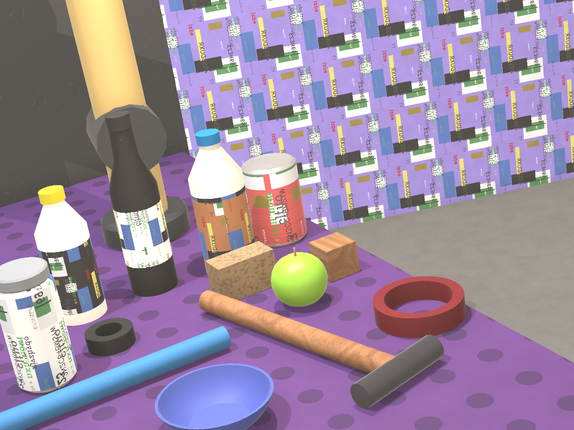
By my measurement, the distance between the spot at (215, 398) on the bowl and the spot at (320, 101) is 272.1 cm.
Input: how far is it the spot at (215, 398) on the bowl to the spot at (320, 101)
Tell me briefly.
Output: 272.1 cm
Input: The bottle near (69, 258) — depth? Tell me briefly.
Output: Depth: 125.1 cm.
